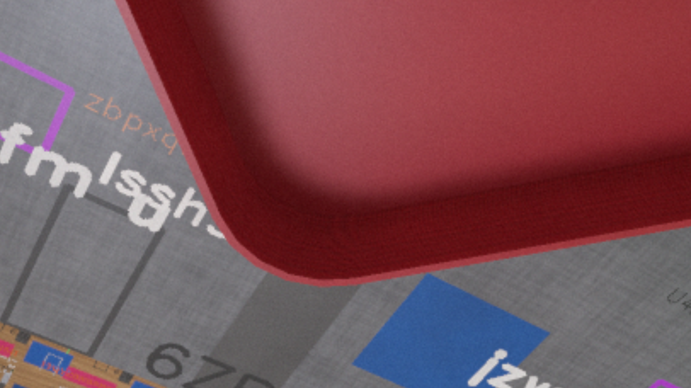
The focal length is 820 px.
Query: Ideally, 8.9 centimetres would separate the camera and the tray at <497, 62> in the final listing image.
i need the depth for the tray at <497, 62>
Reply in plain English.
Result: The tray at <497, 62> has a depth from the camera of 25.8 centimetres.
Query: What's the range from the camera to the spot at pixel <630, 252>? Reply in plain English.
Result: The z-distance from the camera to the spot at pixel <630, 252> is 30.4 centimetres.
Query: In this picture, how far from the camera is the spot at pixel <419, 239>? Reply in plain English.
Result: The camera is separated from the spot at pixel <419, 239> by 27.3 centimetres.
